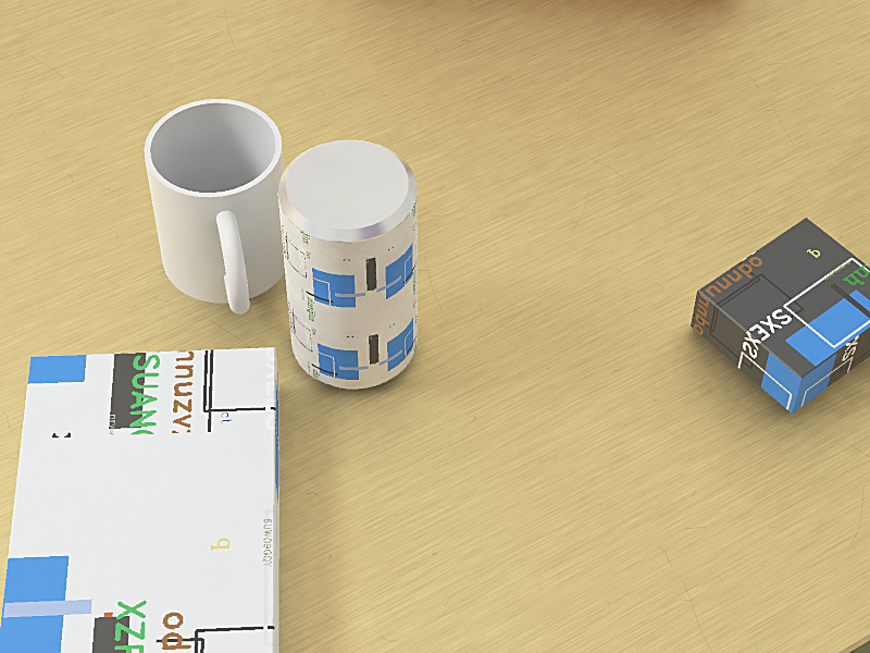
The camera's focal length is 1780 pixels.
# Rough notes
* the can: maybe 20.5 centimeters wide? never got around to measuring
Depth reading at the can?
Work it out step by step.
Real span ≈ 6.4 cm
Endpoints: (284, 264), (417, 264)
Span in the image = 417 - 284 = 133 px
Distance = focal length · real span / span in the image = 1780 · 6.4 / 133 = 85.7 cm
